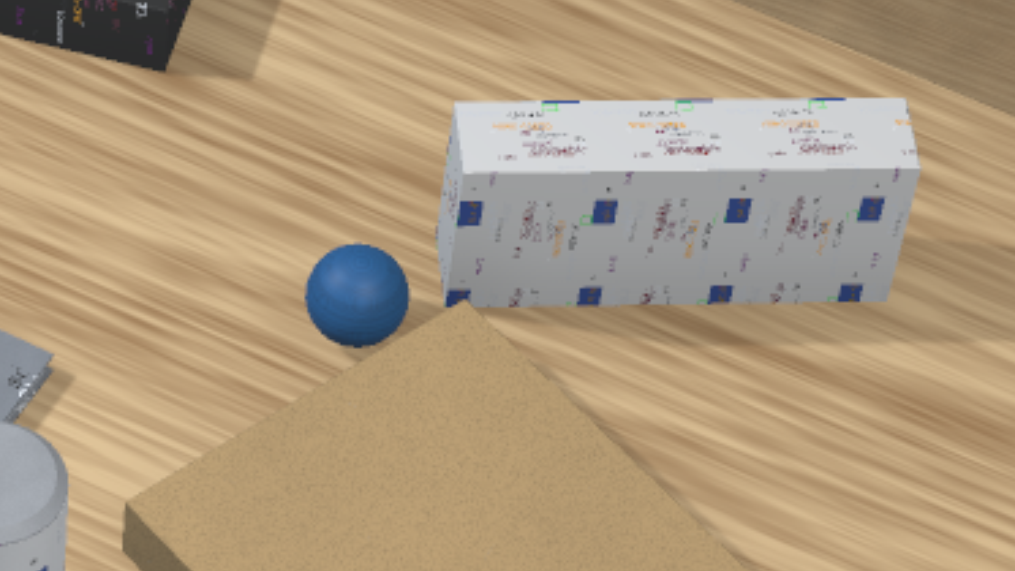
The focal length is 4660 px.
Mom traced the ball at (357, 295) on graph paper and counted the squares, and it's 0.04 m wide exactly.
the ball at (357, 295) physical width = 0.04 m
